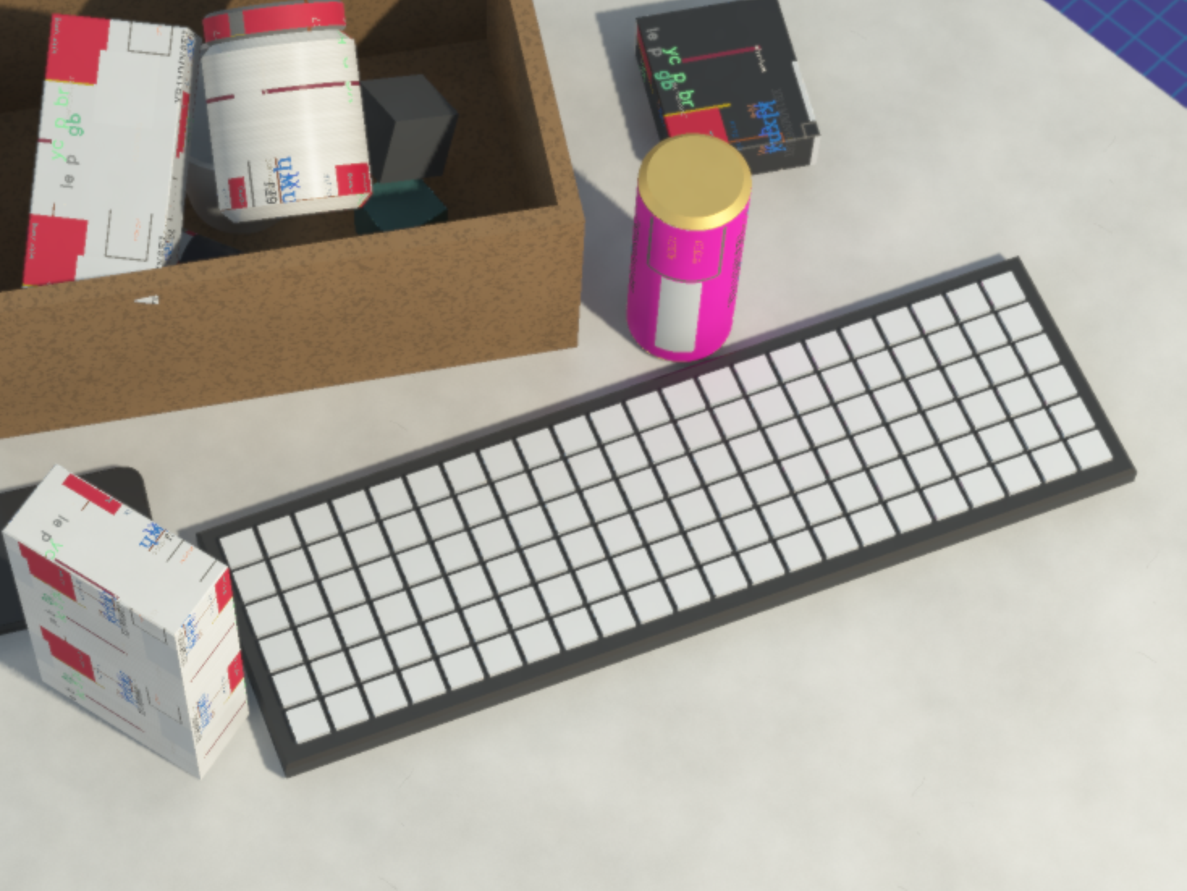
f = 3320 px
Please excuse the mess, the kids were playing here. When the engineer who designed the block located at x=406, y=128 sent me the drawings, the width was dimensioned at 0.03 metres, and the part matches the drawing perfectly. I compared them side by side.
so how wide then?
0.03 metres

